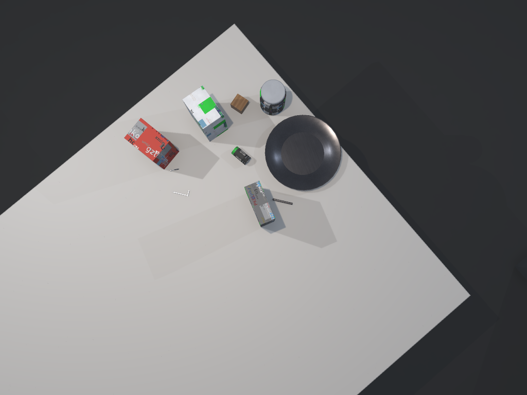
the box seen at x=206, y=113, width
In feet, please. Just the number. 0.2
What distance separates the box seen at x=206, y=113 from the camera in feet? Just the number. 4.5
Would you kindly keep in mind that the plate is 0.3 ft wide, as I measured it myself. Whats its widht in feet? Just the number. 0.3
